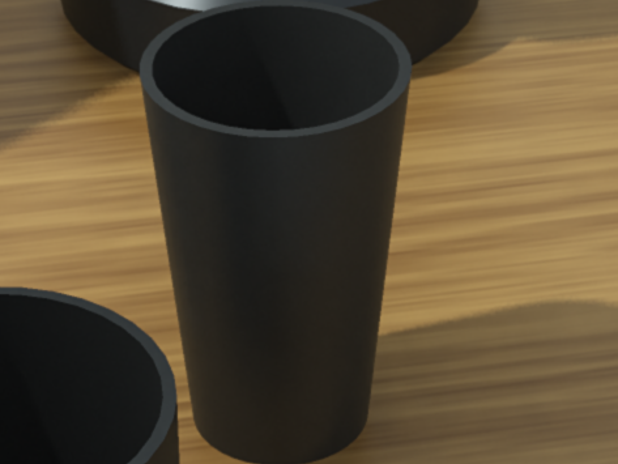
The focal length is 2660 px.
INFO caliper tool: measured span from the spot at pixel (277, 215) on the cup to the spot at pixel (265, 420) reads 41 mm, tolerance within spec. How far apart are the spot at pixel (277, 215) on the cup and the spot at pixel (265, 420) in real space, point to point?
41 mm
